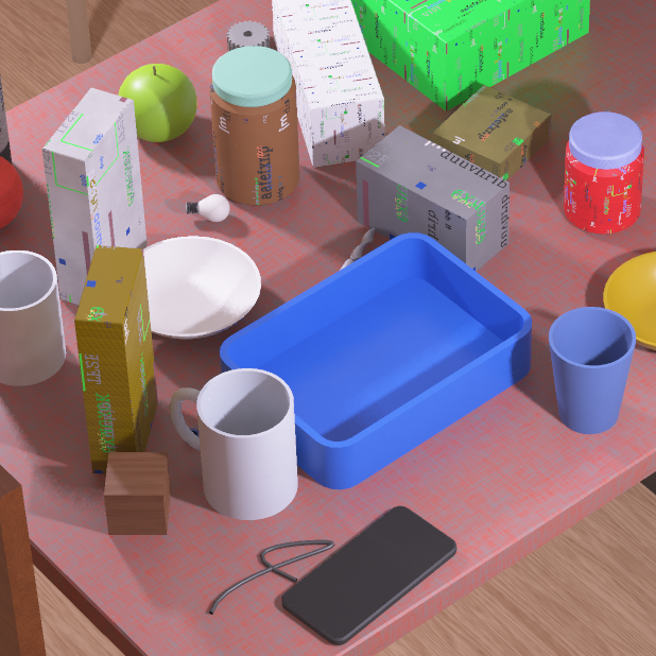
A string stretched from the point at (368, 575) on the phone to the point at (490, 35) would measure 0.63 meters.
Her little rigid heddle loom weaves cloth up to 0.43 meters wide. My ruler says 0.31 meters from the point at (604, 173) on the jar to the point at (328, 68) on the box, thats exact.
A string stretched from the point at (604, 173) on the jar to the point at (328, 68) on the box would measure 0.31 meters.
